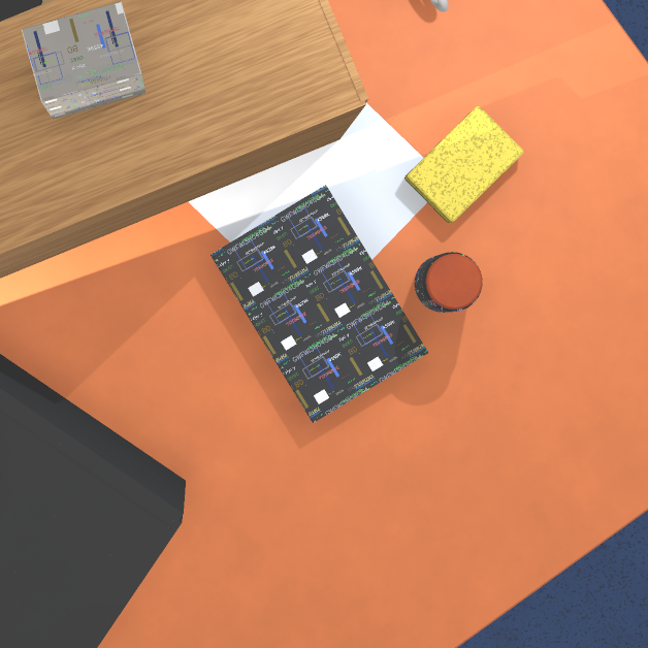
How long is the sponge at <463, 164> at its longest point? ~11 centimetres
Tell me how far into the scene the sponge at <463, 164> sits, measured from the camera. ~246 centimetres
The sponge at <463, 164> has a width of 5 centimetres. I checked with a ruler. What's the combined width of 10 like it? 50 centimetres
